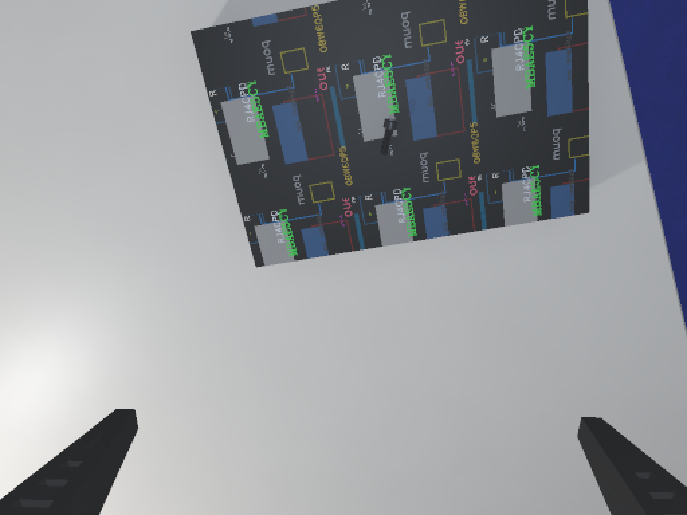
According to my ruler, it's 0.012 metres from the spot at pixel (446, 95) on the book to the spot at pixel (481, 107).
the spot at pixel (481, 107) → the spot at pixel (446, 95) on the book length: 0.012 metres
